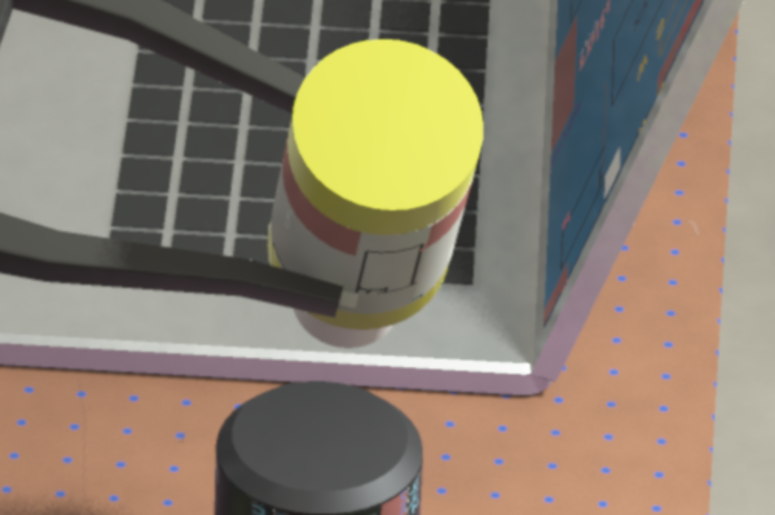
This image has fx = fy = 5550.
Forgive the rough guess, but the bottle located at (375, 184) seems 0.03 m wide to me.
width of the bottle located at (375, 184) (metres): 0.05
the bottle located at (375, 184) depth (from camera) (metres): 1.41
